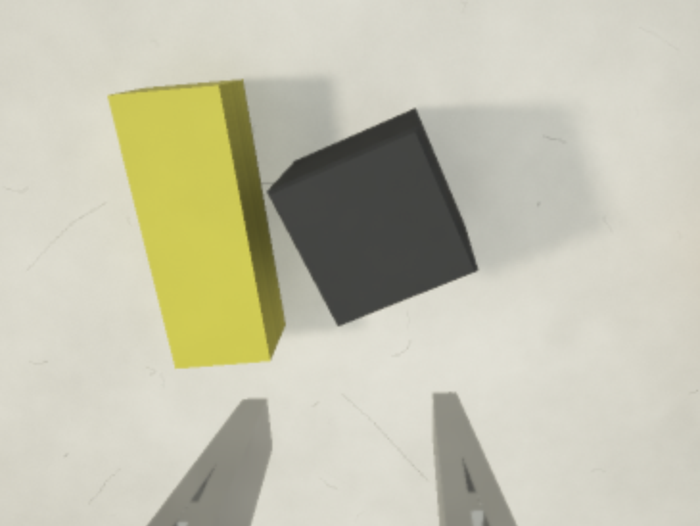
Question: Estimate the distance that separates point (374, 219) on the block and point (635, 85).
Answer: 12.2 centimetres.

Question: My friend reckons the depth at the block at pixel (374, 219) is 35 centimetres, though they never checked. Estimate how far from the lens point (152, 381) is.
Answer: 29.5 centimetres.

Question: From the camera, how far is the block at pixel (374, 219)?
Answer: 19.9 centimetres.

